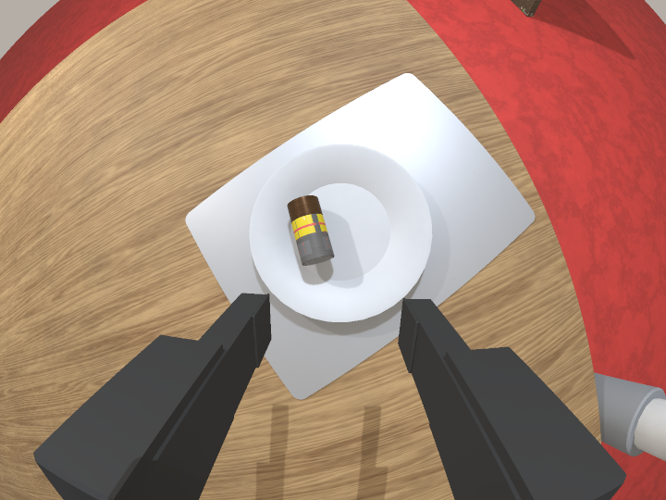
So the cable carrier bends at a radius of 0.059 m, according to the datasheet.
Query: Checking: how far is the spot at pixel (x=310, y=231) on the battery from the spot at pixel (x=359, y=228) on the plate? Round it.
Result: Roughly 0.05 m.
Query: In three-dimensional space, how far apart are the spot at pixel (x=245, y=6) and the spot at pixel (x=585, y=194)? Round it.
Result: roughly 1.33 m
